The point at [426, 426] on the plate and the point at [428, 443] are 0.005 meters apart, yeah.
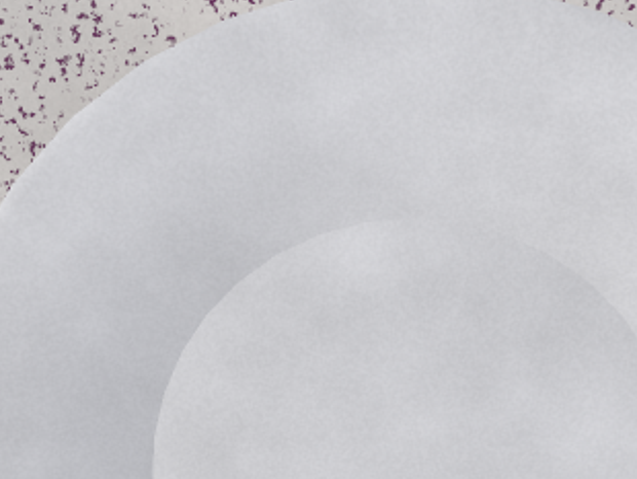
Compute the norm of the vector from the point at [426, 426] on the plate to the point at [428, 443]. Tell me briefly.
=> I get 0.005 meters.
